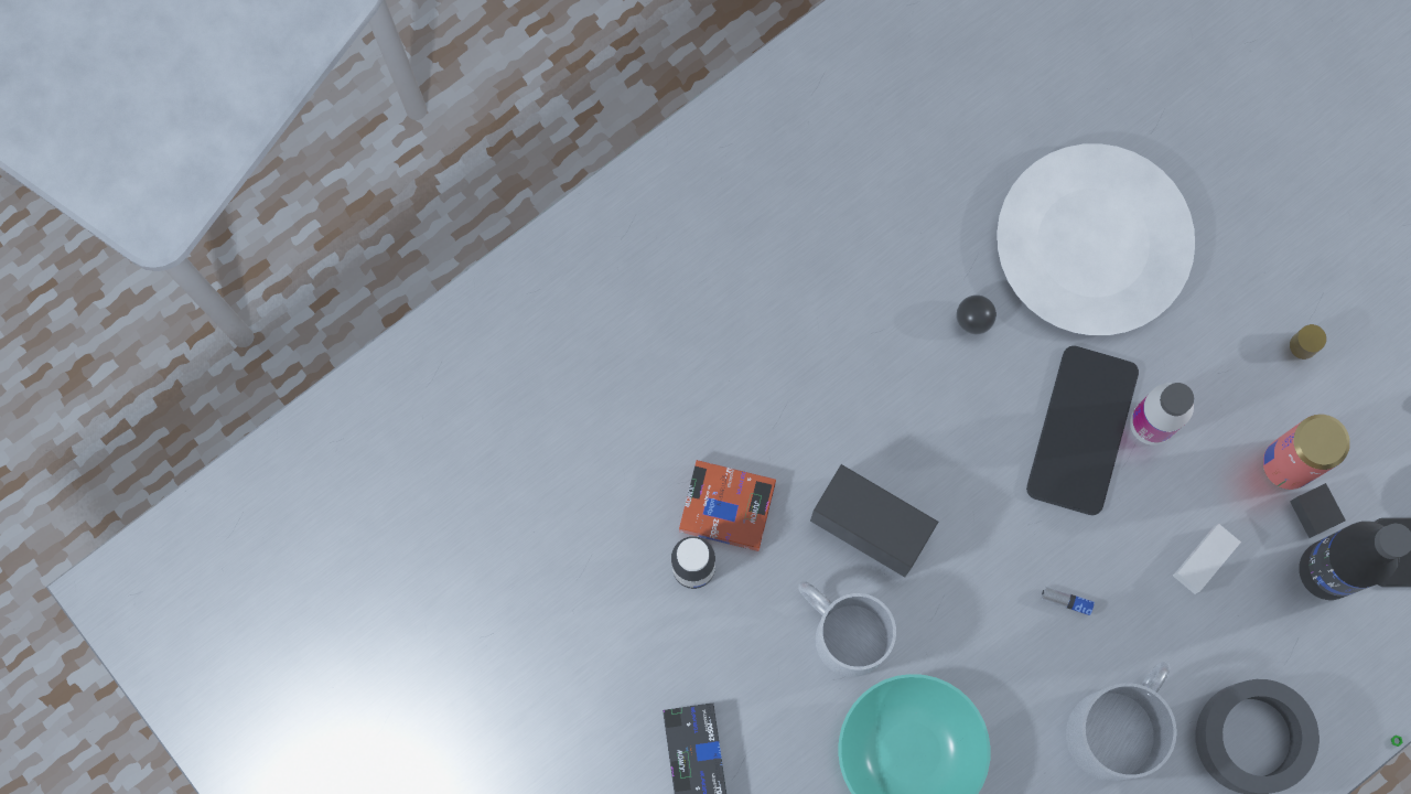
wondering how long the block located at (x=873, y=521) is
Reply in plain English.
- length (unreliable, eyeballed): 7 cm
close to 11 cm
